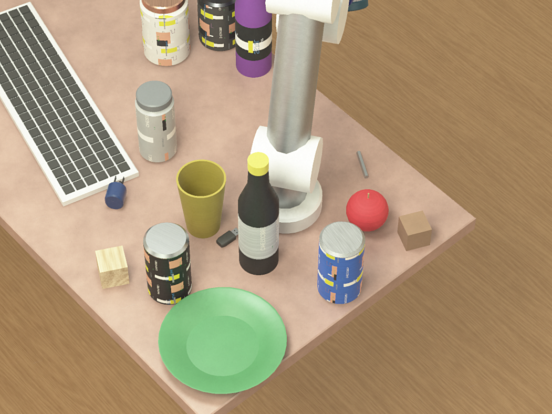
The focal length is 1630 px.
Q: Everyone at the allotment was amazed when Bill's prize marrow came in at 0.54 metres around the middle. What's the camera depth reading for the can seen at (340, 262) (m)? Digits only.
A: 2.32
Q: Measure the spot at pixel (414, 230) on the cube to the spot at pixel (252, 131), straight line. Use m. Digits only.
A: 0.34
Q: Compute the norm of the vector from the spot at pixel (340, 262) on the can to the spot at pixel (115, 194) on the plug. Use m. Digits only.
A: 0.39
